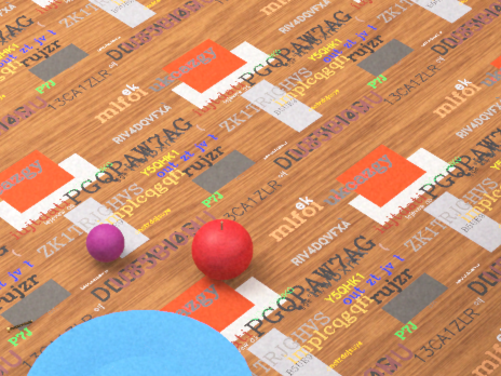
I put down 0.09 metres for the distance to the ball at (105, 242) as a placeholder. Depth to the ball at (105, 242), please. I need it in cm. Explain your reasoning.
True size ≈ 3.8 cm
Edges: (86, 243), (124, 243)
Size in pixels = 124 − 86 = 38 px
Focal length ≈ 1570 px
Depth = focal length × true size ÷ size in pixels = 1570 × 3.8 ÷ 38 = 157.0 cm
